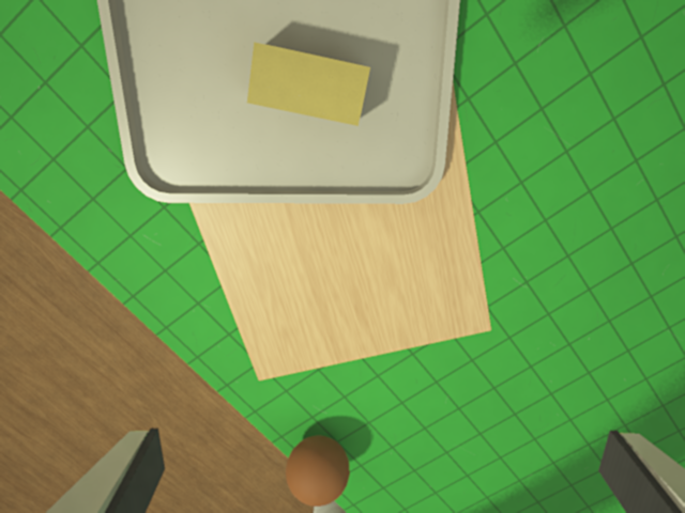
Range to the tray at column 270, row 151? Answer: approximately 325 mm
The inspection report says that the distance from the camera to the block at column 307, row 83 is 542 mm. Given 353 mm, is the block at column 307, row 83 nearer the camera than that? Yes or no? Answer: no
